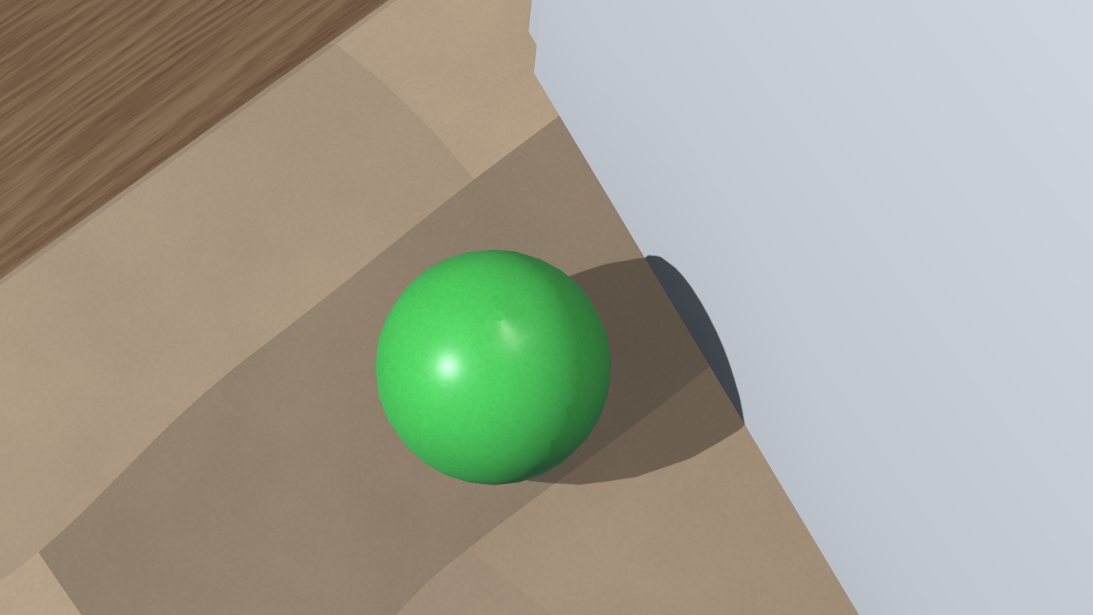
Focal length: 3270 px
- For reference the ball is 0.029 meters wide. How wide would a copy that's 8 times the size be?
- 0.232 meters
